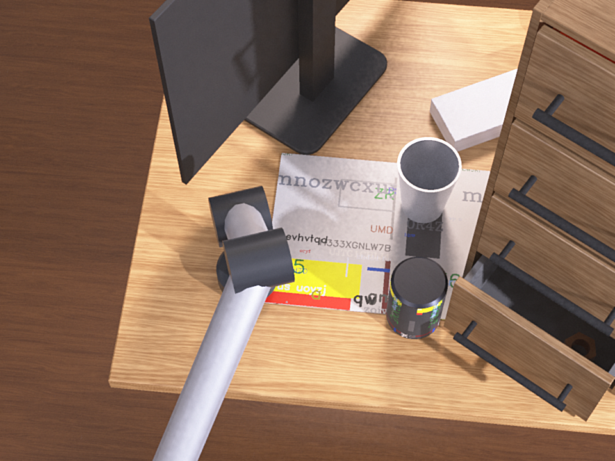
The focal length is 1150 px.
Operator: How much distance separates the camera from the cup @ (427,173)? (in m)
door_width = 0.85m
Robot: ~1.63m.
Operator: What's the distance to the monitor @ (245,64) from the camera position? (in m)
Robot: ~1.51m.
